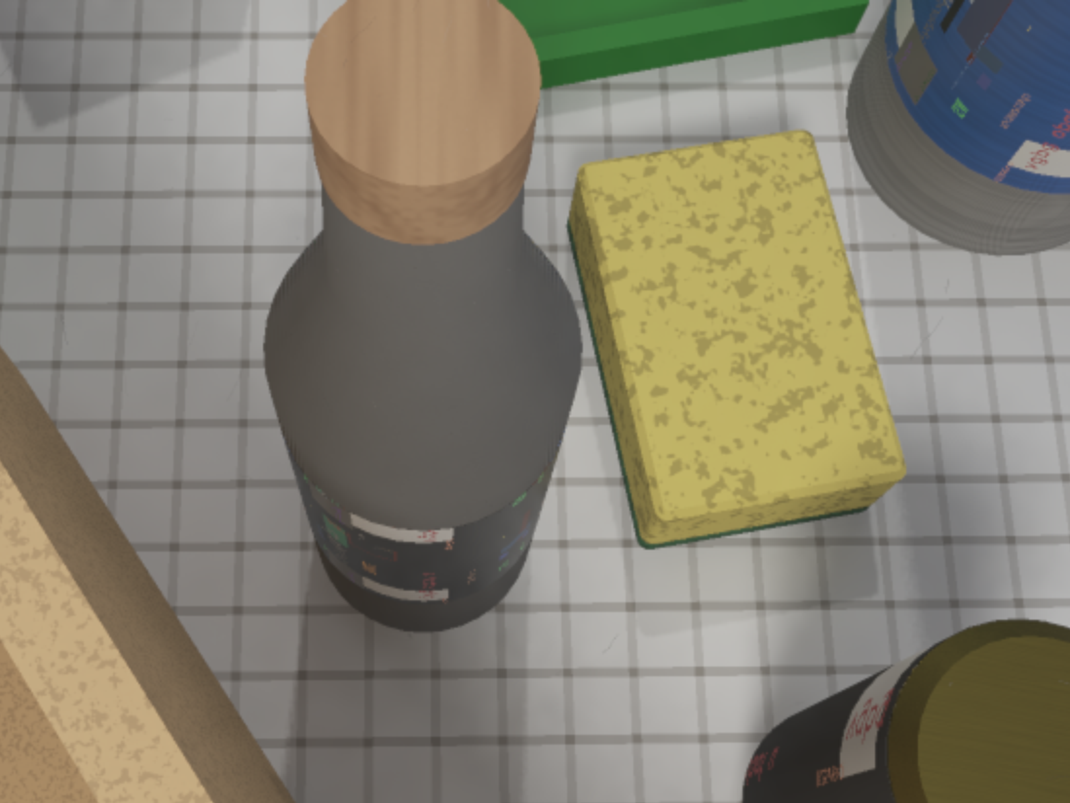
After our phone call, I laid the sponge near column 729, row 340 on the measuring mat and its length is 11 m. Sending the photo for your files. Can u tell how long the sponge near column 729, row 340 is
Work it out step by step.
11 m can't be right, so I'll go by the picture.
Distance ≈ 39.9 cm
Edges: (691, 147), (776, 527)
Span in the image = √((776 − 691)² + (527 − 147)²) = 389 px
Focal length ≈ 1460 px
Physical span = distance × span in the image / focal length = 39.9 × 389 / 1460 = 10.6 cm
